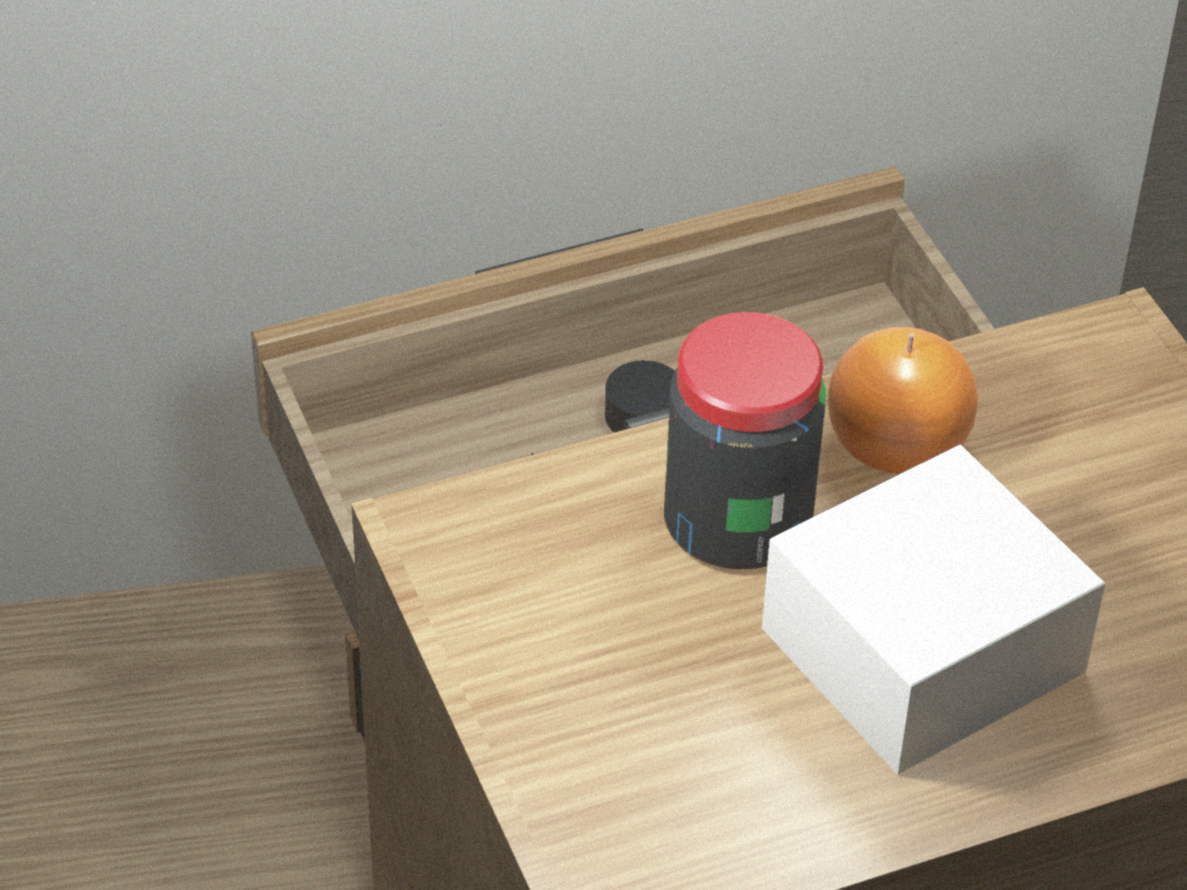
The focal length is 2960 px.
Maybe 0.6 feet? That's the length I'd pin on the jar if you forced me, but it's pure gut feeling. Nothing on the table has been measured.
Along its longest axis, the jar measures 0.4 feet.
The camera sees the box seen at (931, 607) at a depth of 4.1 feet.
